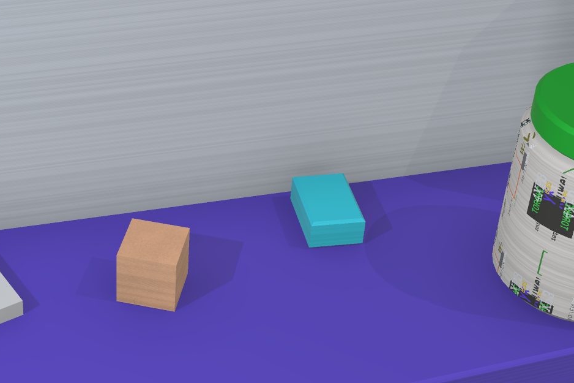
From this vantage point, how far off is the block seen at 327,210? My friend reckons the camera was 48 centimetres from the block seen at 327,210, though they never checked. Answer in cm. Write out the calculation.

Actual span: about 3.1 cm
Edges: (296, 212), (358, 207)
Span in the image = sqrt((358 - 296)^2 + (212 - 207)^2) = 62 px
Focal length: about 1270 px
Depth = focal length * actual span / span in the image = 1270 * 3.1 / 62 = 63.5 cm
